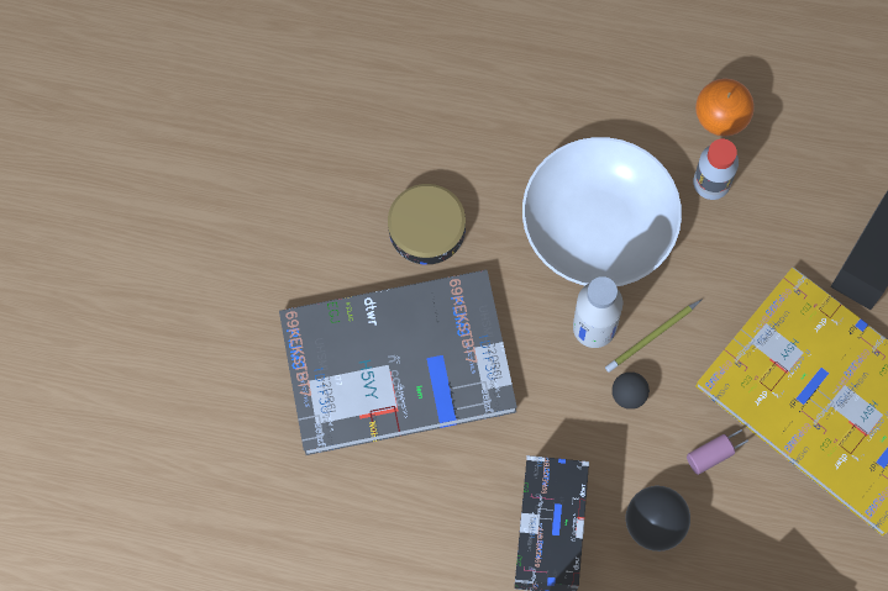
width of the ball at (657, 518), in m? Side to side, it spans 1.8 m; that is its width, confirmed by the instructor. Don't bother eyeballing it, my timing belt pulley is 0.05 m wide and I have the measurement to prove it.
That 1.8 m doesn't fit this picture. I'd estimate 0.06 m.

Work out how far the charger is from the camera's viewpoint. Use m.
I'd estimate 1.85 m.

